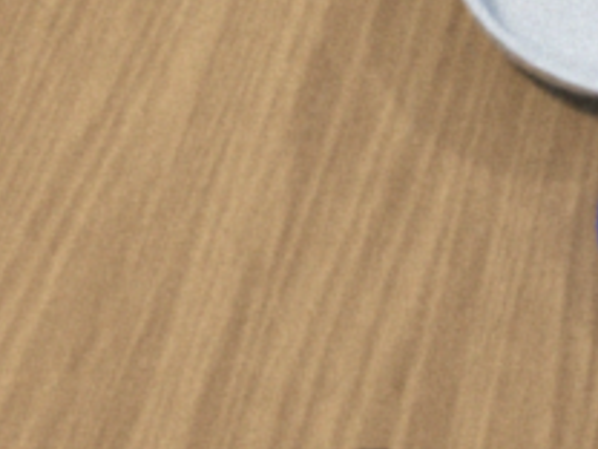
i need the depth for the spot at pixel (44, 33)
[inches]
10
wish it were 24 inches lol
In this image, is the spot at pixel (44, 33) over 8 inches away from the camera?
yes
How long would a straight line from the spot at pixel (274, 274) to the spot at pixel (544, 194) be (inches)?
3
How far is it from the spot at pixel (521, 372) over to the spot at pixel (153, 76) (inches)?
5
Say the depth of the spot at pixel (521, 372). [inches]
9
